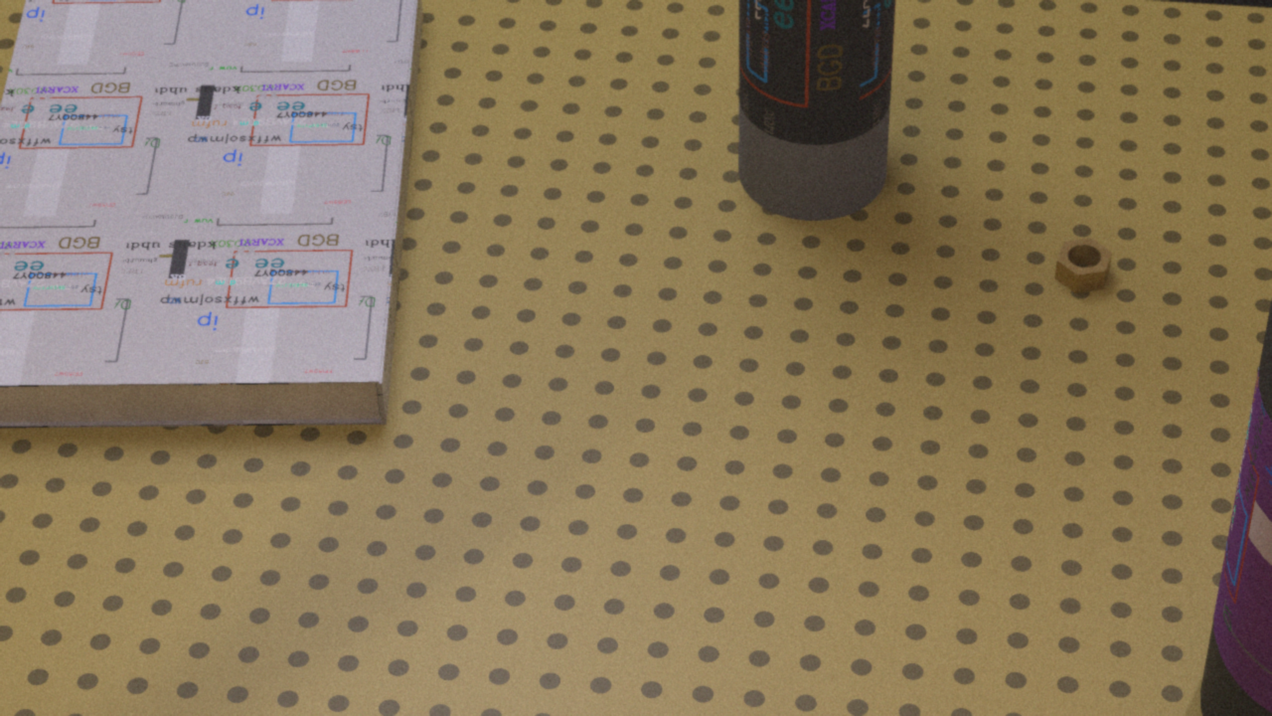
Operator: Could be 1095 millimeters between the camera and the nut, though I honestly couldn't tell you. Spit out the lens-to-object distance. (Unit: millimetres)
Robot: 1162 millimeters.
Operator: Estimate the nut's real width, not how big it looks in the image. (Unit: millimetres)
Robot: 21 millimeters.
